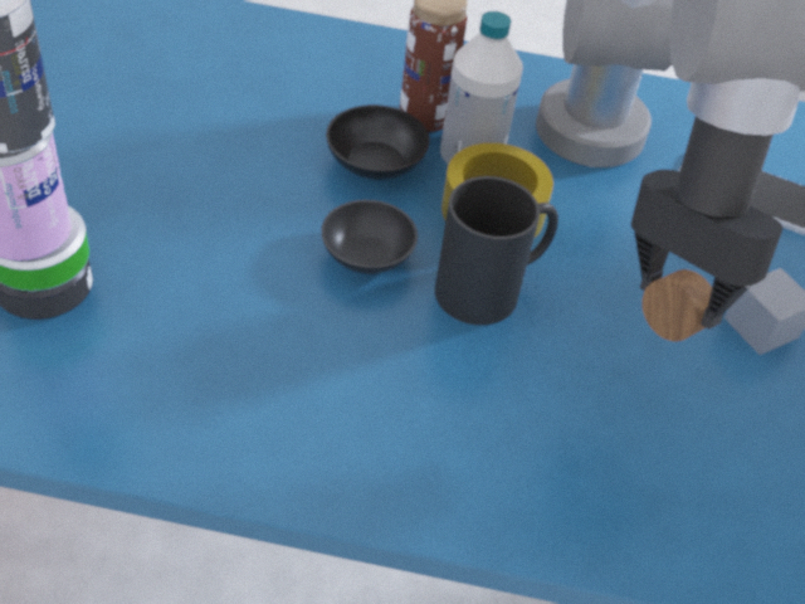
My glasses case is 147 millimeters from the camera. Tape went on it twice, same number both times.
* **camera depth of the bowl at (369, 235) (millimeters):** 999
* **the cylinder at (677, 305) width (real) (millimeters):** 57
